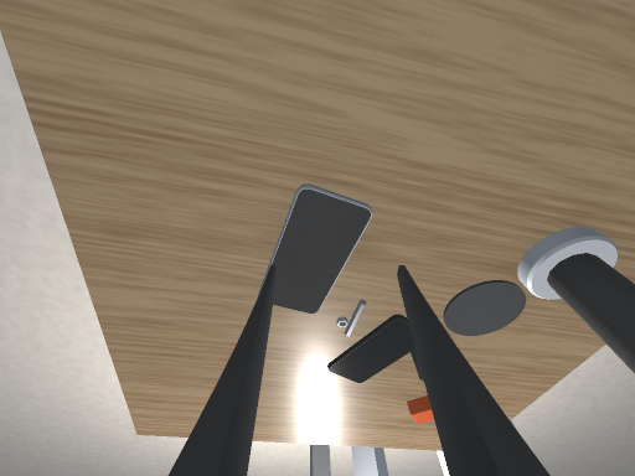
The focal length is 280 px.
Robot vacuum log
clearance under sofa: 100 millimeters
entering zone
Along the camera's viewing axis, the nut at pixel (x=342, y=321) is 361 millimeters out.
